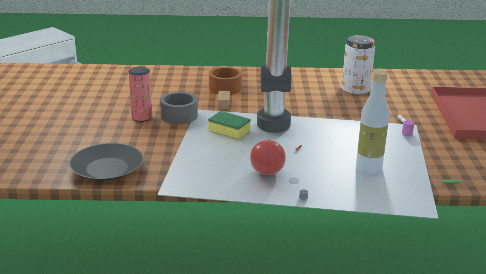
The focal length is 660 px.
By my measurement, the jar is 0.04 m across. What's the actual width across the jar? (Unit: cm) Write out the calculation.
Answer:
Physical size ≈ 4.0 cm (as stated)
So the width is 4.0 cm.
